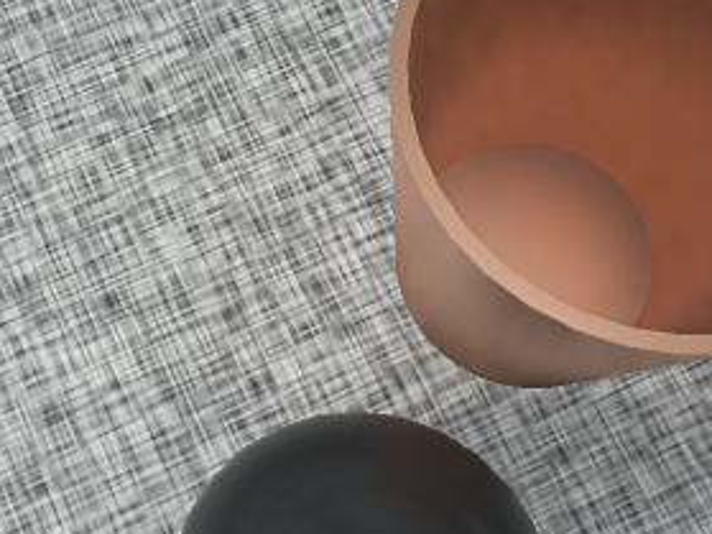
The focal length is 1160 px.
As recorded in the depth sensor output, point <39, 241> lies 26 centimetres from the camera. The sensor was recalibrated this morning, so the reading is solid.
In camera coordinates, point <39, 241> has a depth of 26 centimetres.
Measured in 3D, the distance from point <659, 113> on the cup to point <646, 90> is 0.6 centimetres.
